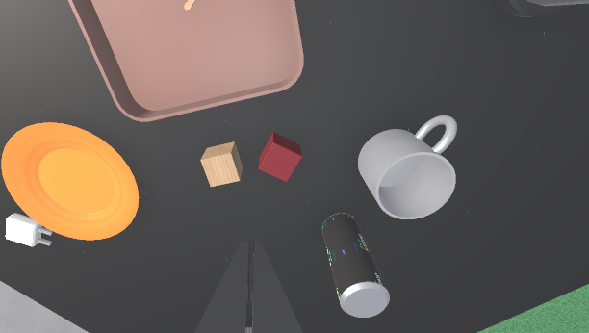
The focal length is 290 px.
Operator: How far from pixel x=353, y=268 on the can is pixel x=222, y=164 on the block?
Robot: About 0.19 meters, straight-line.
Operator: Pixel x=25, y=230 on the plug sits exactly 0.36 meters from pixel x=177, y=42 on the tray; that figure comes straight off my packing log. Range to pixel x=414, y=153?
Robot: 0.317 meters.
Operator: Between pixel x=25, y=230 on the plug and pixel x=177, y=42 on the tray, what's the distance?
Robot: It comes to 0.36 meters.
